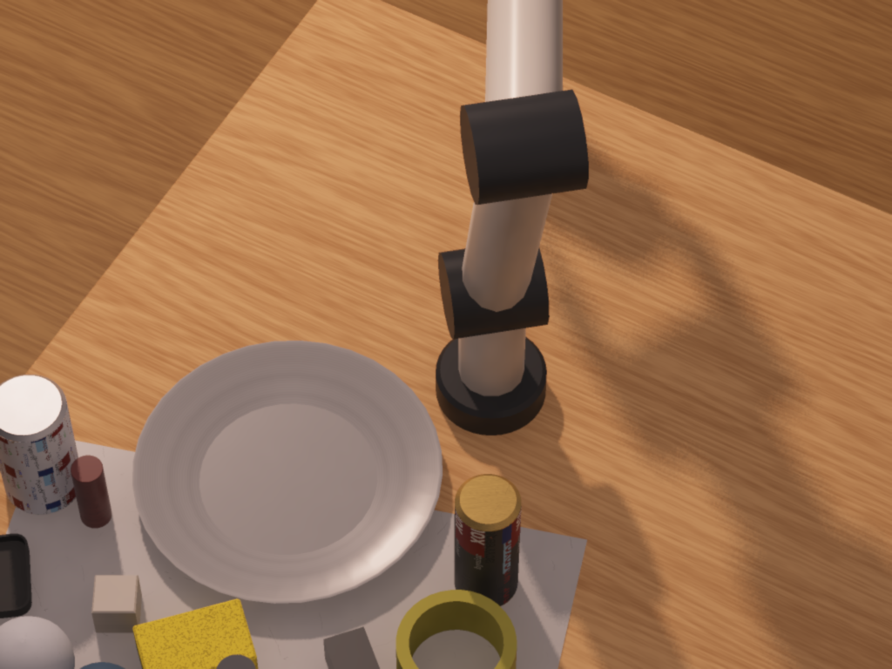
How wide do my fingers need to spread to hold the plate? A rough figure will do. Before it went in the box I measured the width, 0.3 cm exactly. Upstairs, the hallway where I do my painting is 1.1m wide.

That 0.3 cm doesn't fit this picture. I'd estimate 0.3m.

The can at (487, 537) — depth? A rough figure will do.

It's about 2.1m away.

